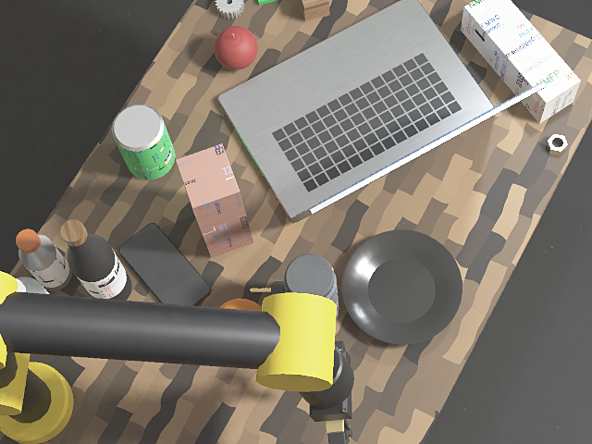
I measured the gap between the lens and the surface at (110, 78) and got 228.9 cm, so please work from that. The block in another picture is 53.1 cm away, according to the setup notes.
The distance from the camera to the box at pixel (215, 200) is 132.5 cm.
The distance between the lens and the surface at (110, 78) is 228.9 cm.
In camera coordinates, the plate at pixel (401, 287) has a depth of 145 cm.
